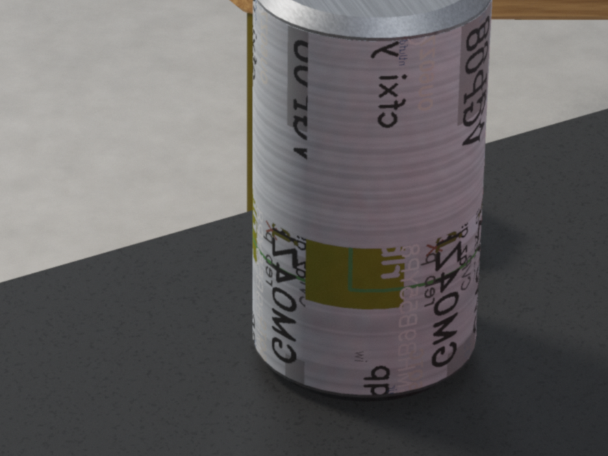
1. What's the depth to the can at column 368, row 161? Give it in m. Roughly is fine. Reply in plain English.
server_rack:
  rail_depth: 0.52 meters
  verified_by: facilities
The depth is 0.74 meters.
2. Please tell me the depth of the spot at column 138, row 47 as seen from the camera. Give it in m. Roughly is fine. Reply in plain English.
I'd estimate 3.01 meters.
